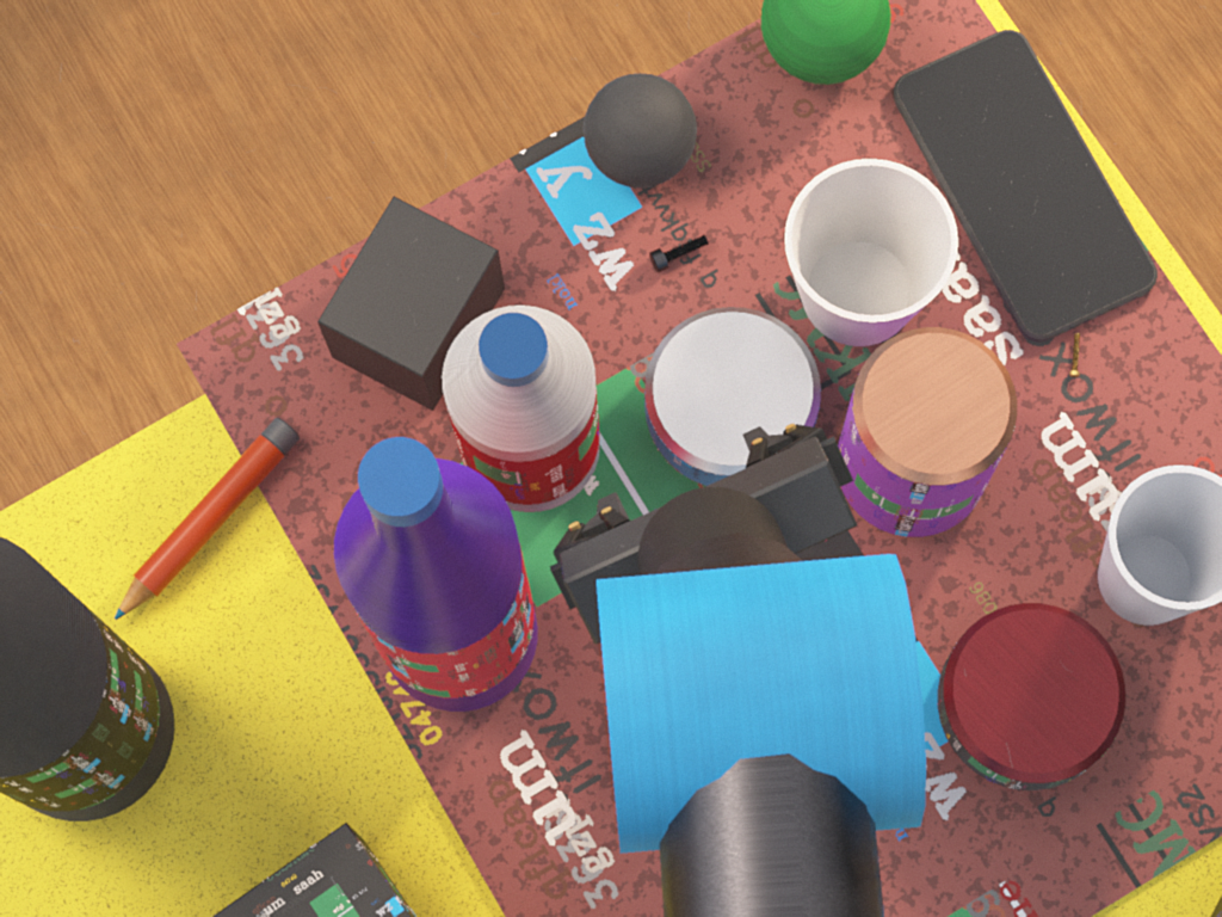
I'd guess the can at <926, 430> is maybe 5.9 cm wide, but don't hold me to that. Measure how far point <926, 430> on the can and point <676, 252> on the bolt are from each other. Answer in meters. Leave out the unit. 0.193
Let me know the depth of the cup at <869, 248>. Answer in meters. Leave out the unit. 1.246
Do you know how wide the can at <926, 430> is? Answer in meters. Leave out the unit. 0.071
